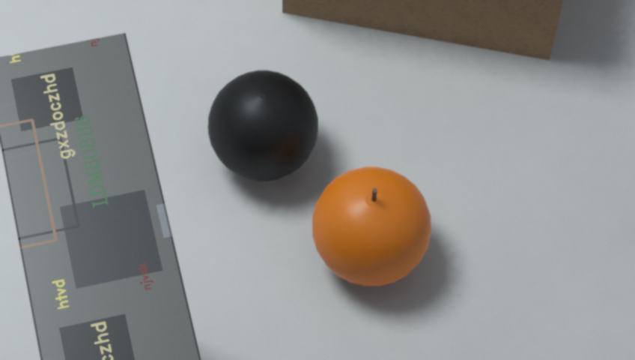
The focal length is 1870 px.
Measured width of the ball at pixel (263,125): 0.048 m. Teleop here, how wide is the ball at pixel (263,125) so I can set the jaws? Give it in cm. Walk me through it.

True size = 4.8 cm (given)
So the width is 4.8 cm.
